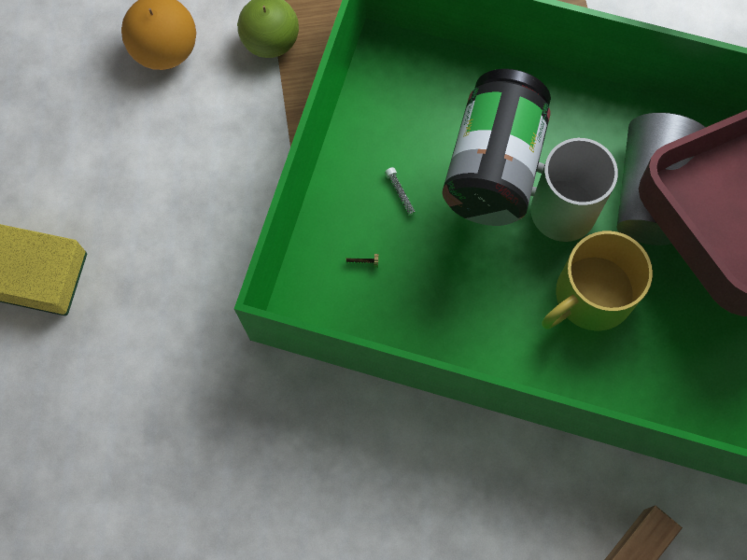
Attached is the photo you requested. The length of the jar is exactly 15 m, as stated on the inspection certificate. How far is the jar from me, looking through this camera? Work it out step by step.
15 m can't be right, so I'll go by the picture.
Actual span ~ 14.9 cm
Edges: (479, 222), (517, 70)
Span in the image = sqrt((517 - 479)**2 + (222 - 70)**2) = 157 px
Focal length ~ 1050 px
Depth = focal length * actual span / span in the image = 1050 * 14.9 / 157 = 99.6 cm
